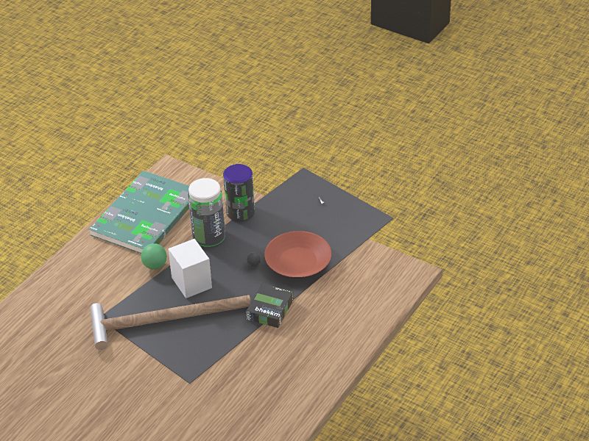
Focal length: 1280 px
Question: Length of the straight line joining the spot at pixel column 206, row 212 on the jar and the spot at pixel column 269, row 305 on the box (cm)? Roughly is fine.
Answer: 26 centimeters

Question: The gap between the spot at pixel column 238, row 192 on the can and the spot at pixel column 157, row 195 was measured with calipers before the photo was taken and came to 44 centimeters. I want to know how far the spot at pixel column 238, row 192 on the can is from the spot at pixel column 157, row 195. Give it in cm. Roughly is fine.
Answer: 44 centimeters

